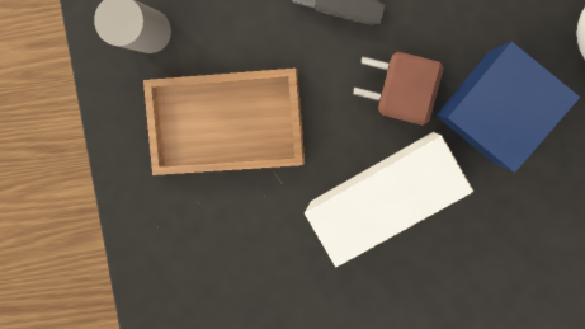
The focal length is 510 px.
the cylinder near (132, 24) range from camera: 28.5 cm
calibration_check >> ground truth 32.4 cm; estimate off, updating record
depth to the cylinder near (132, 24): 32.4 cm
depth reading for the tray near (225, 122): 36.7 cm
